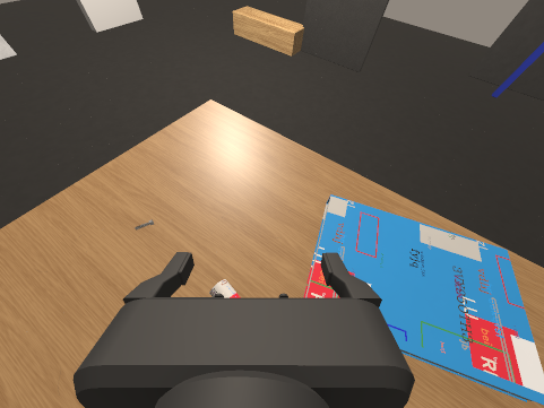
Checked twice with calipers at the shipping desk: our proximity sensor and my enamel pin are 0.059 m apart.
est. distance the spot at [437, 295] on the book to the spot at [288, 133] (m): 1.498
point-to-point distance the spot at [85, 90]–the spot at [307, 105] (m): 1.831
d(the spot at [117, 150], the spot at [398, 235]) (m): 1.662
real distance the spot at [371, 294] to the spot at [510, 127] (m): 2.787
